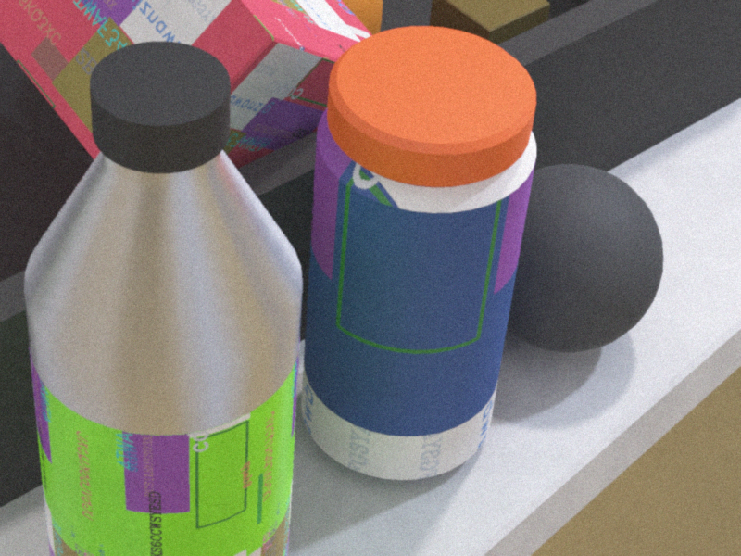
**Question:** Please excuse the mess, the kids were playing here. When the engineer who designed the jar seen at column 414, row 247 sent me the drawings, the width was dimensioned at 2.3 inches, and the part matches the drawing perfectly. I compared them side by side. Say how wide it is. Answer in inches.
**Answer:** 2.3 inches

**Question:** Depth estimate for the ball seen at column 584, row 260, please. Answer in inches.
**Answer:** Approx. 21 inches

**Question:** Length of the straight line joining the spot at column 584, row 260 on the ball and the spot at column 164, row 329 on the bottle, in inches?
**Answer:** Approx. 7.6 inches

